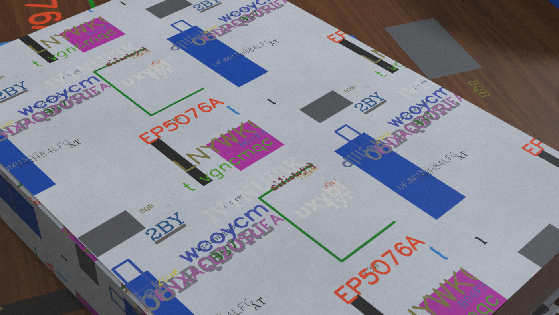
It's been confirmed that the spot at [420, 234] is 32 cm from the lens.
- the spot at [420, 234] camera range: 32 cm
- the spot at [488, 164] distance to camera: 35.2 cm
